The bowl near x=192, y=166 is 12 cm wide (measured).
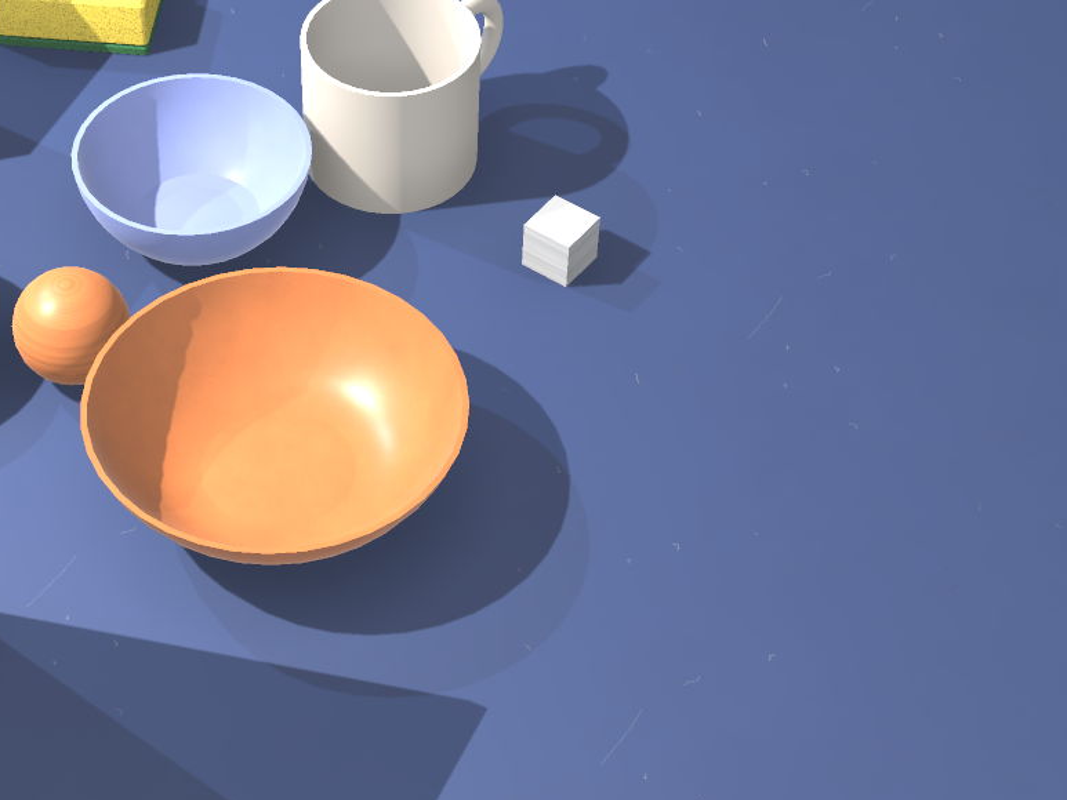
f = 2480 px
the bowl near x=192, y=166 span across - 12 cm
